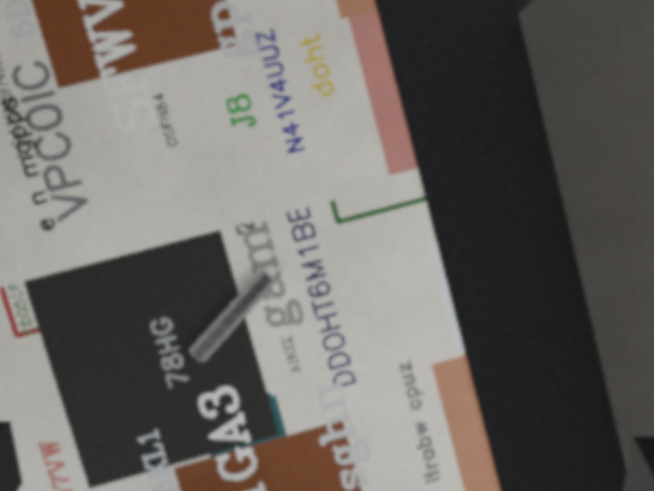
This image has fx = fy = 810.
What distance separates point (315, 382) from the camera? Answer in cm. Roughly 31.7 cm.
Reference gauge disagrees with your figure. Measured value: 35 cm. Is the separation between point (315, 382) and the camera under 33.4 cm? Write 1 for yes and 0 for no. 0
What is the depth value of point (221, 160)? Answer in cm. That's 34.3 cm.
